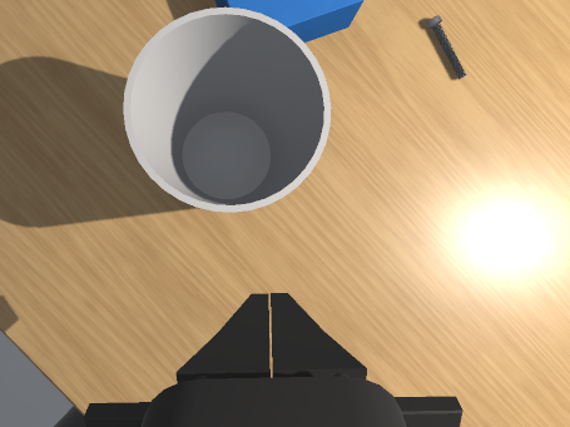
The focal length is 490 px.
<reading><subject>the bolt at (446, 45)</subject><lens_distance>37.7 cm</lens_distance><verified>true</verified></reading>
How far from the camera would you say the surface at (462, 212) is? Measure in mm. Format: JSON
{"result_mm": 377}

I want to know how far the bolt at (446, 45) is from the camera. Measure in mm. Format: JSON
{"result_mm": 377}

